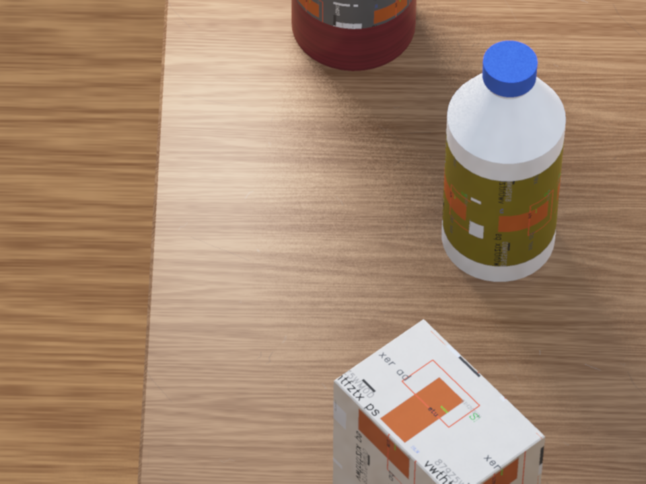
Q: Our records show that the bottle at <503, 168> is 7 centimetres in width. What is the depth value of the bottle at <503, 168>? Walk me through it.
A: True size = 7.0 cm (as stated)
Edges: (446, 156), (561, 165)
Apparent size = sqrt((561 - 446)^2 + (165 - 156)^2) = 115 px
Focal length: about 3580 px
Depth = focal length * true size / apparent size = 3580 * 7.0 / 115 = 217.9 cm
